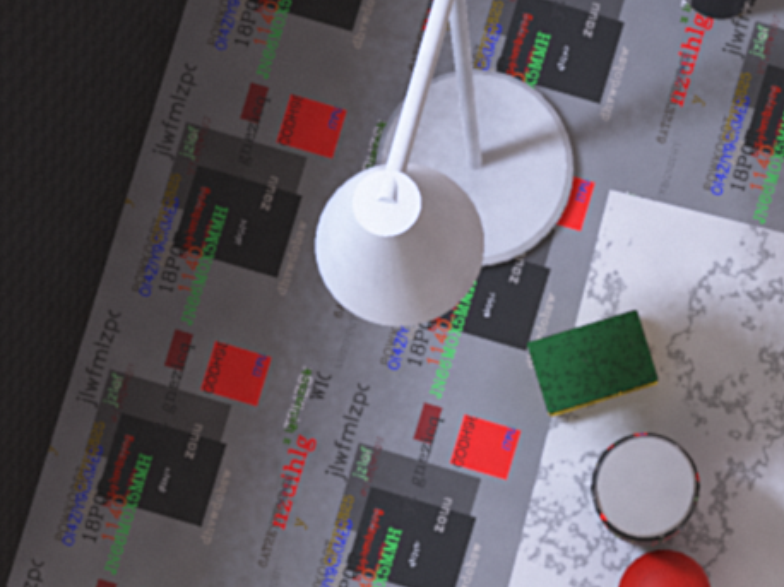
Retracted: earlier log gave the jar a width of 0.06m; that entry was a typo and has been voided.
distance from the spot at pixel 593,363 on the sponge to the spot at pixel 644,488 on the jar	0.16m
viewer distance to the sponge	1.65m
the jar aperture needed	0.08m
